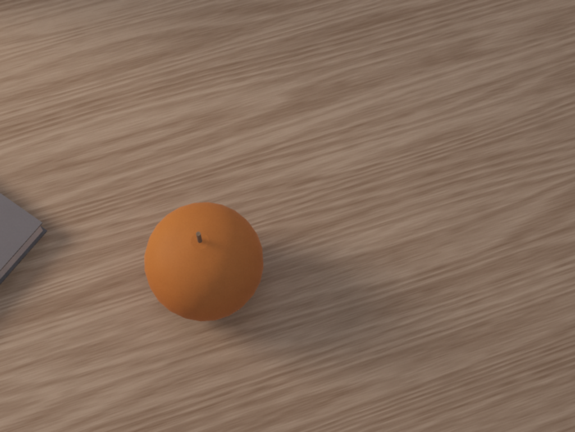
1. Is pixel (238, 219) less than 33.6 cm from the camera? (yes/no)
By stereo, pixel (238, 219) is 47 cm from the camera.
No
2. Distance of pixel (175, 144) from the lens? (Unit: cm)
54.1 cm
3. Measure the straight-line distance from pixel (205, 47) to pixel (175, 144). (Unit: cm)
7 cm
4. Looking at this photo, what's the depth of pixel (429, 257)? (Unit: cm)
51.4 cm
